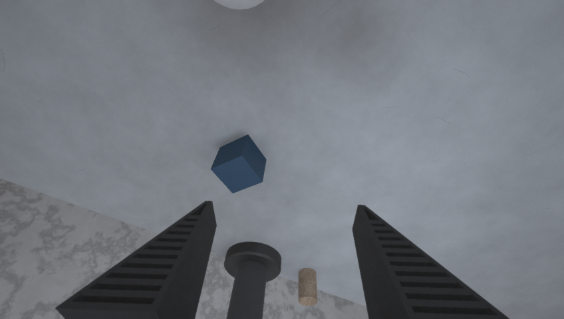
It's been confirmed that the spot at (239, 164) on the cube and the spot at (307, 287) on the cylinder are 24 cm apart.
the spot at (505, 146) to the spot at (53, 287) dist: 72.7 cm
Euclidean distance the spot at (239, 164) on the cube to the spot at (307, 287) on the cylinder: 24 cm
